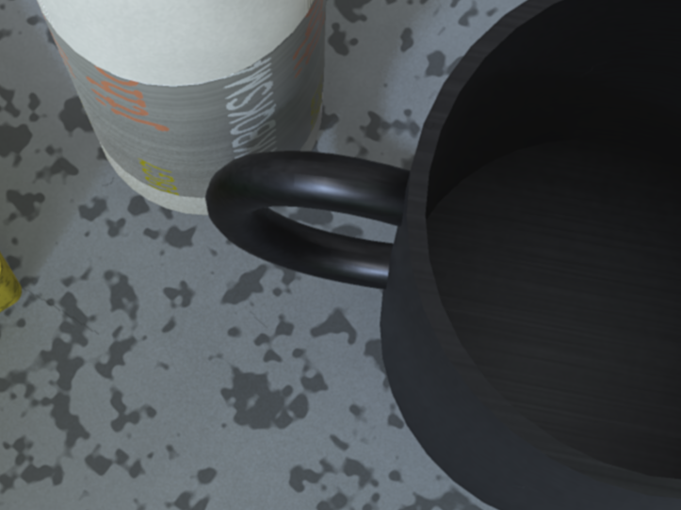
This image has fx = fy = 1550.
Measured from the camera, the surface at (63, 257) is 34.5 cm away.
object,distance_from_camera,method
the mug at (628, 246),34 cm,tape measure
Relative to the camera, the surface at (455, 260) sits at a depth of 33.9 cm.
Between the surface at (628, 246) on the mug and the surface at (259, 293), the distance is 8.1 cm.
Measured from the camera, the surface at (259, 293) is 34 cm away.
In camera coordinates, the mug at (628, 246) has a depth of 34 cm.
